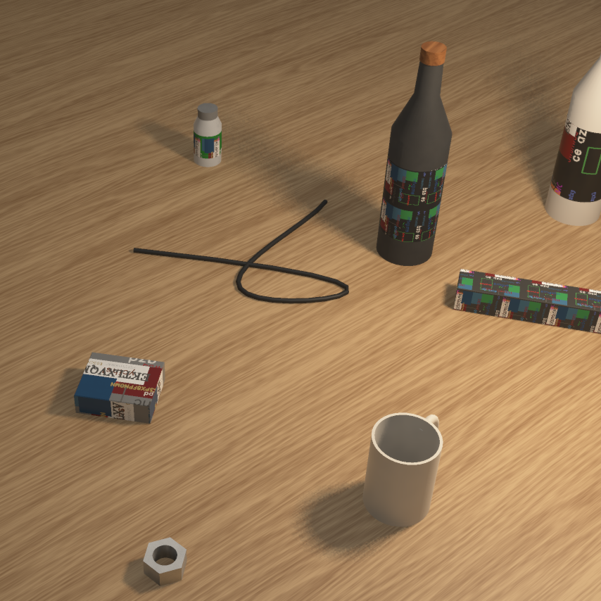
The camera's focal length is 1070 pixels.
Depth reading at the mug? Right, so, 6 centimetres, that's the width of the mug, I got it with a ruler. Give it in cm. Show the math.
Actual size = 6.0 cm (as stated)
Endpoints: (367, 463), (437, 473)
Apparent size = √((437 − 367)² + (473 − 463)²) = 71 px
Depth = focal length × actual size / apparent size = 1070 × 6.0 / 71 = 90.4 cm
